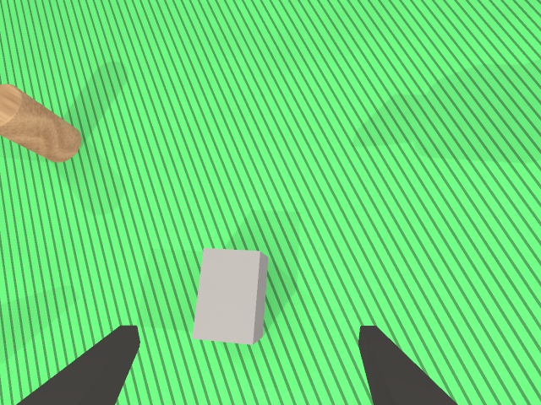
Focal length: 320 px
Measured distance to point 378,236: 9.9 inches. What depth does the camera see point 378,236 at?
9.9 inches
